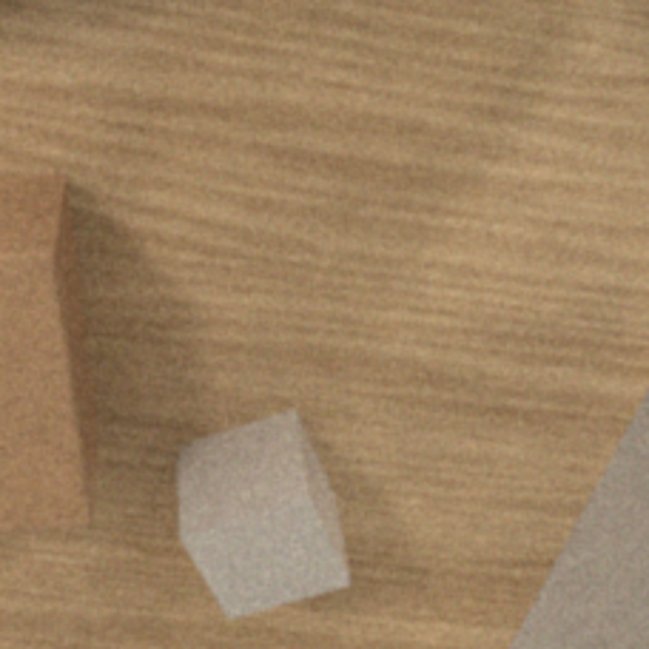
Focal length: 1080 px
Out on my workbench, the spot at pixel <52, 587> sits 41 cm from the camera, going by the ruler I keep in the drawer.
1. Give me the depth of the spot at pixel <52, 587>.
41 cm
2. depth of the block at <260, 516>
34 cm
